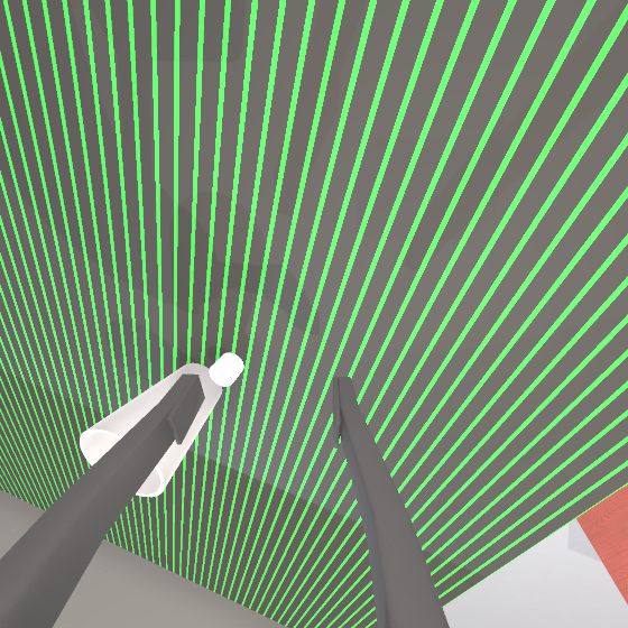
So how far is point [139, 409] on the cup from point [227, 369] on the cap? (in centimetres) 6.3
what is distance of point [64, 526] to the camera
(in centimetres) 8.4
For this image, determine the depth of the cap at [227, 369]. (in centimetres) 21.1
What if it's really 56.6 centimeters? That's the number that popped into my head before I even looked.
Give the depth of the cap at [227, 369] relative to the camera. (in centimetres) 21.1
